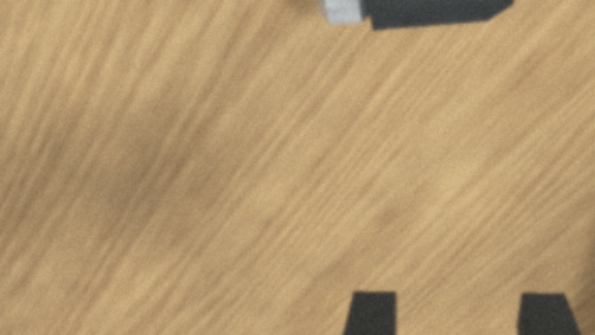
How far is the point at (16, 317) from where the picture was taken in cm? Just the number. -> 33.8
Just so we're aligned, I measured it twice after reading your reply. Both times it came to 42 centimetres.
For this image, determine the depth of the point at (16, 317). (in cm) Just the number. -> 42
